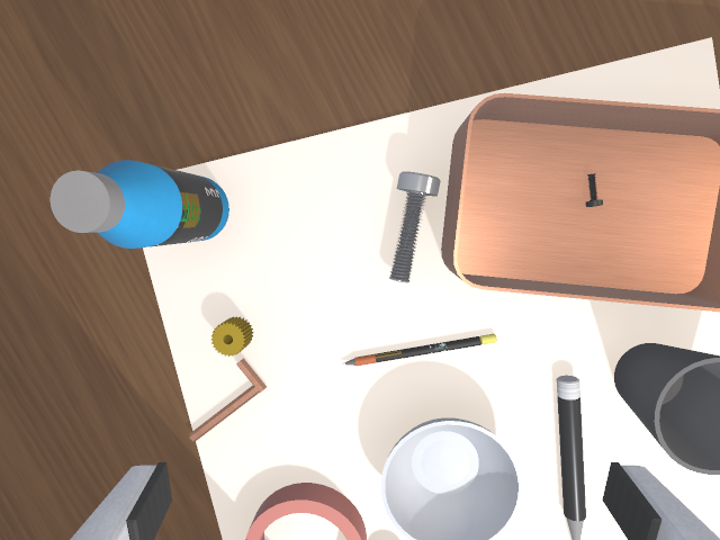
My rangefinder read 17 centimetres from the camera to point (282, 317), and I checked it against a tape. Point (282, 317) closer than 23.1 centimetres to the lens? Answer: Yes
